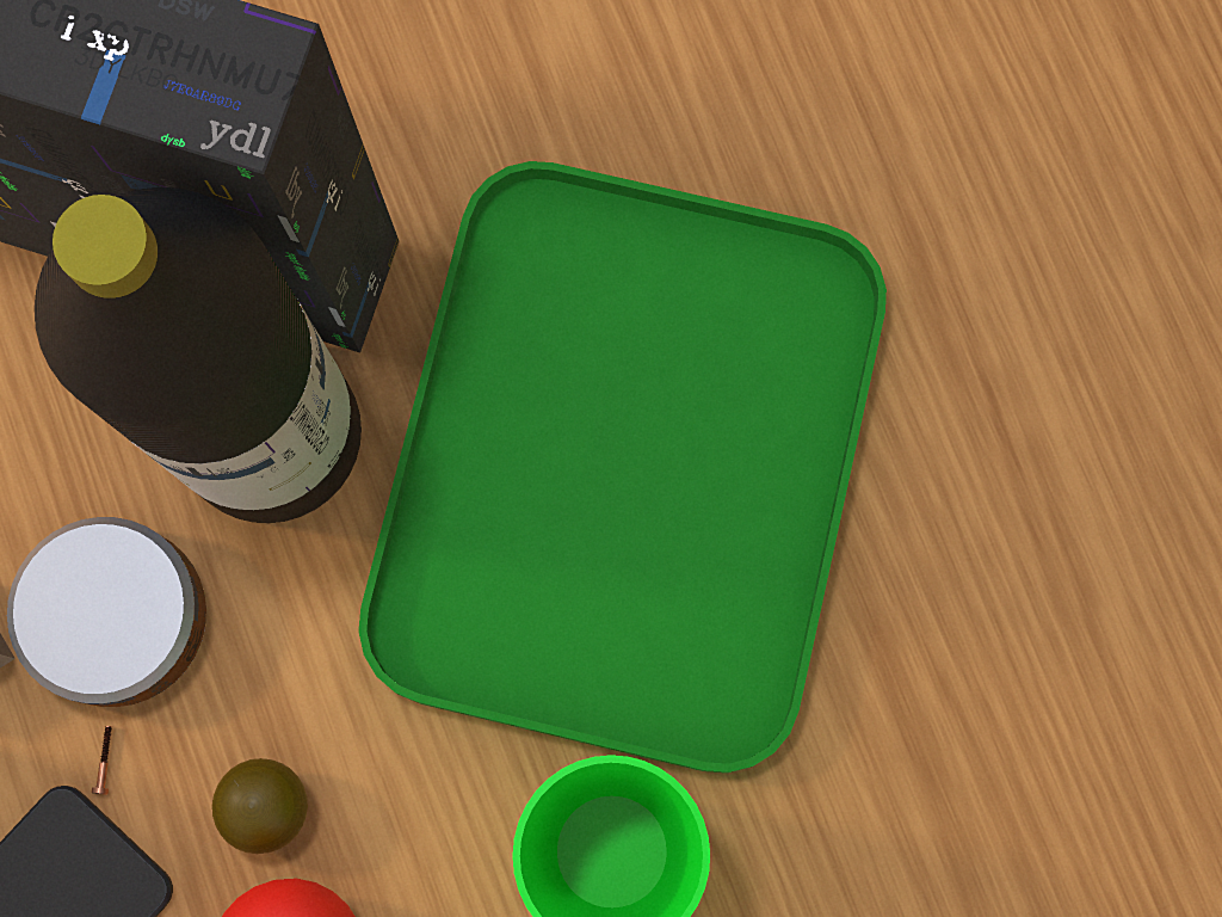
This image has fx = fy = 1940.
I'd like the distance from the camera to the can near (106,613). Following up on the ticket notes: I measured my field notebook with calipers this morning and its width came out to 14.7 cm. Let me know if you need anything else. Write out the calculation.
Actual span ≈ 8.8 cm
Edge pixels: (25, 559), (186, 667)
Apparent span = sqrt((186 - 25)^2 + (667 - 559)^2) = 194 px
Distance from the camera = focal length * actual span / apparent span = 1940 * 8.8 / 194 = 88.0 cm
